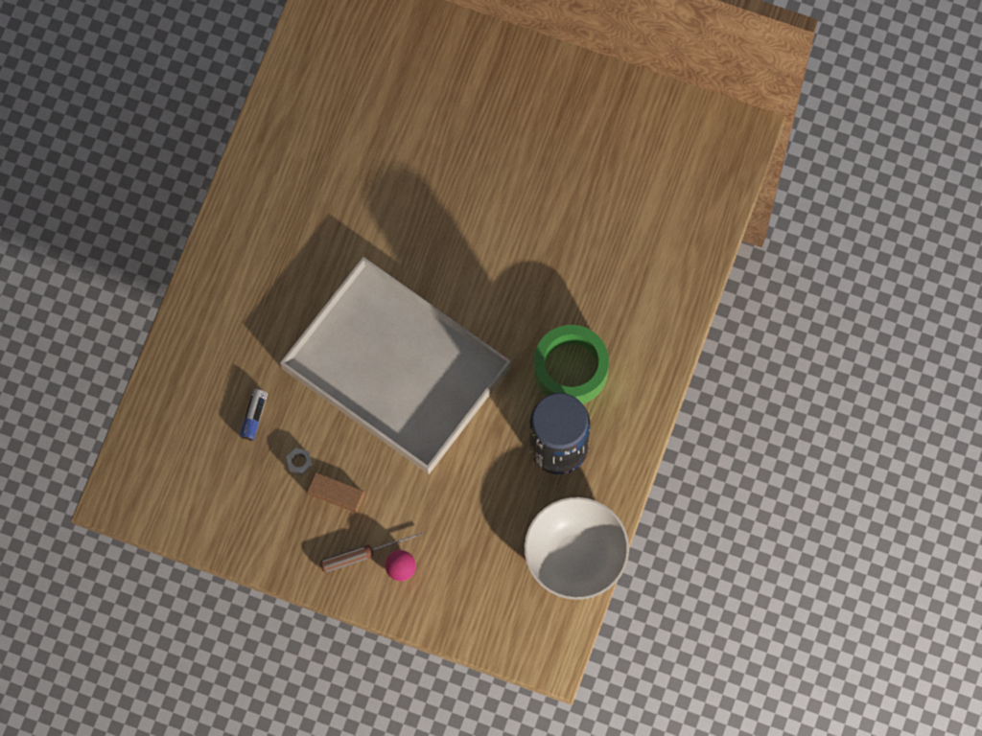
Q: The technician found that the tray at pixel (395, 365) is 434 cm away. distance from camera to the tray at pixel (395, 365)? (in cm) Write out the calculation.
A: Depth ≈ 434.0 cm (as stated)
Answer: 434.0 cm
